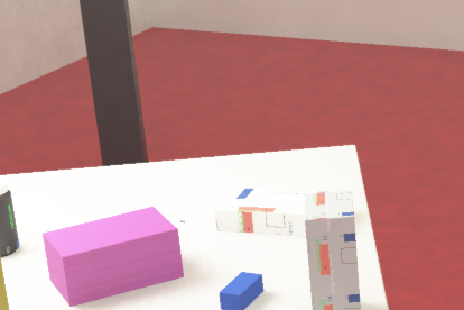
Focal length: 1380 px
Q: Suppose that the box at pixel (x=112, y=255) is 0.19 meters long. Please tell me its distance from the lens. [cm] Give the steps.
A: Real span = 19.0 cm (from the question)
Edges: (48, 271), (178, 239)
Span in the image = √((178 - 48)² + (271 - 239)²) = 134 px
Depth = focal length × real span / span in the image = 1380 × 19.0 / 134 = 195.7 cm
